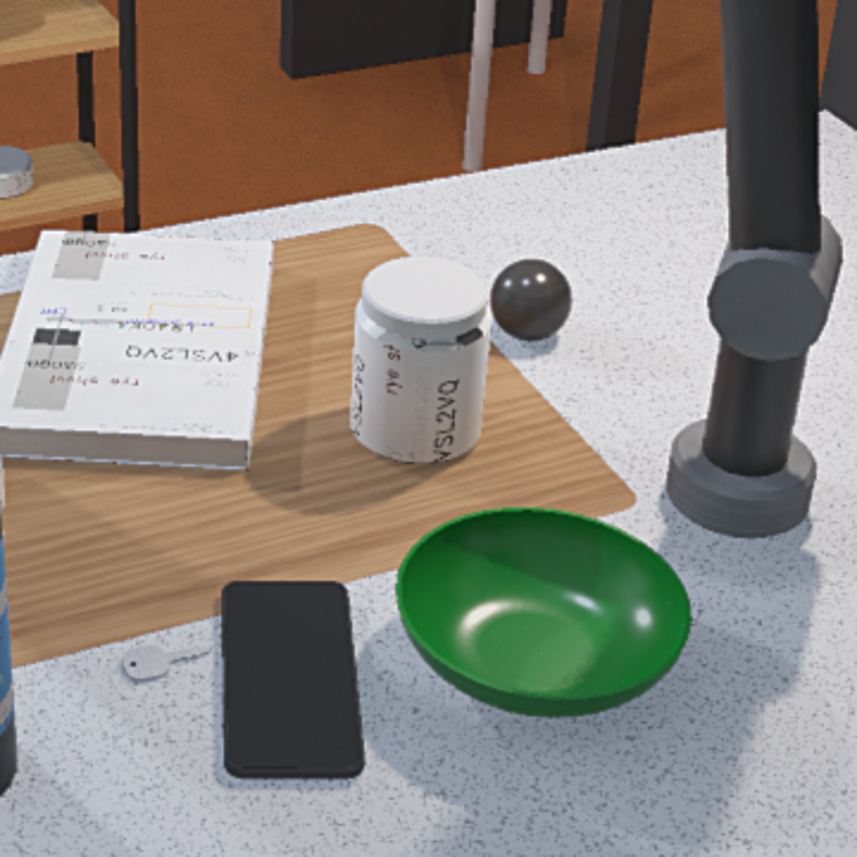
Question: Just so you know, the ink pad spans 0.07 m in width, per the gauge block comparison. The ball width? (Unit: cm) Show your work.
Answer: Distance from the camera: about 131.9 cm
Opposite edges: (502, 328), (557, 272)
Size in the image = sqrt((557 - 502)^2 + (328 - 272)^2) = 78 px
Focal length: about 1960 px
Real size = distance from the camera * size in the image / focal length = 131.9 * 78 / 1960 = 5.2 cm
